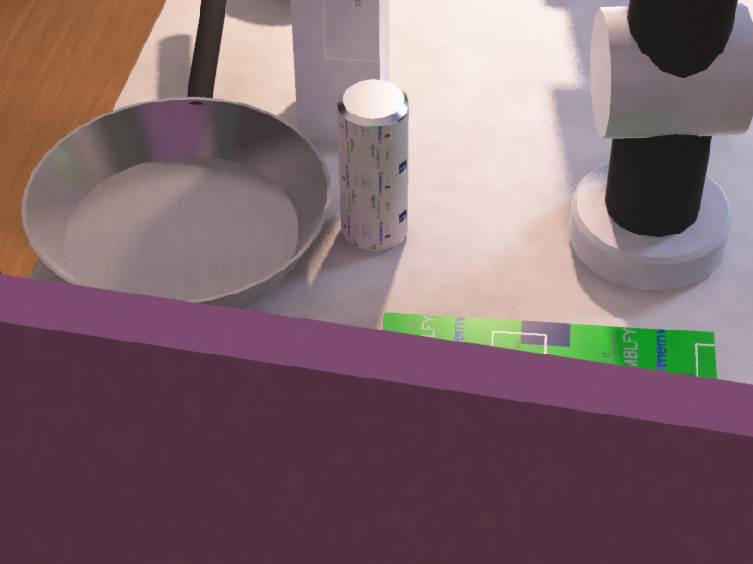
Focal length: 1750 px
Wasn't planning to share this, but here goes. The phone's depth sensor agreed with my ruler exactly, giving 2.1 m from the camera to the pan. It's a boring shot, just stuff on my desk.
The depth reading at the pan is 2.1 m.
